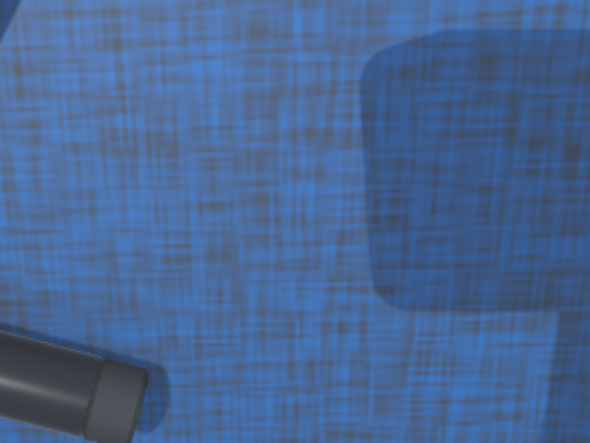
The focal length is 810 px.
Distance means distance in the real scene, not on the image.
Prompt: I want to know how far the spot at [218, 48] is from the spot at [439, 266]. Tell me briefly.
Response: Estimated: 2.3 inches.

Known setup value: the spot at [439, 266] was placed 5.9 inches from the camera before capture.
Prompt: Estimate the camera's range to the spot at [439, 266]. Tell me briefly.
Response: From what you told me, 5.9 inches.

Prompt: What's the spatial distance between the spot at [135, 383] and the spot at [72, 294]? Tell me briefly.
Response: 0.8 inches

